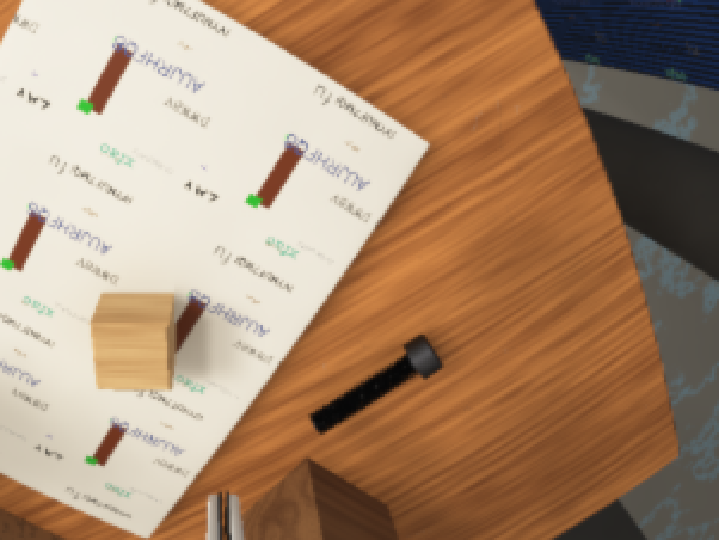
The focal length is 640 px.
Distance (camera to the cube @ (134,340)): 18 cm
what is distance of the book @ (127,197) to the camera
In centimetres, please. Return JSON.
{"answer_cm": 18.7}
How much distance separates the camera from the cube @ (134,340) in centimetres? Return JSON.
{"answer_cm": 18}
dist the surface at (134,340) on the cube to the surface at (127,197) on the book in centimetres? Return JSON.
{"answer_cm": 4.5}
